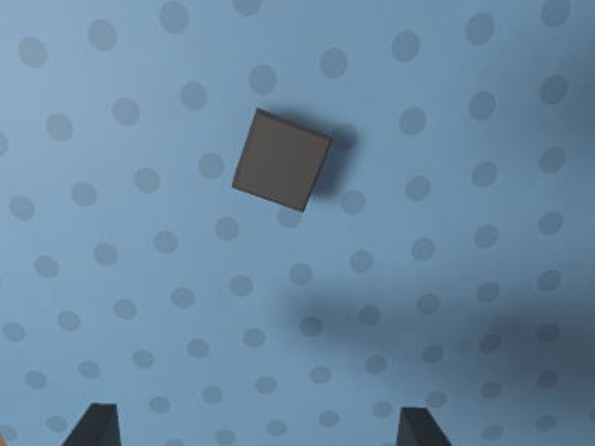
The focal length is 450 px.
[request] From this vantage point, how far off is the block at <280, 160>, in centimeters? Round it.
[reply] 14 cm.
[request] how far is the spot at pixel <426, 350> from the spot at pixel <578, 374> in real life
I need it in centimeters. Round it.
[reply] 7 cm.
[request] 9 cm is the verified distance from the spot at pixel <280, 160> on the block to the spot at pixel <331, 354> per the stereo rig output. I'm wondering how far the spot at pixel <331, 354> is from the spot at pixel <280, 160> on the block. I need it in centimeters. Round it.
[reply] 9 cm.
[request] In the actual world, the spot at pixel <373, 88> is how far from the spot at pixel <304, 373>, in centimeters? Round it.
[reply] 11 cm.
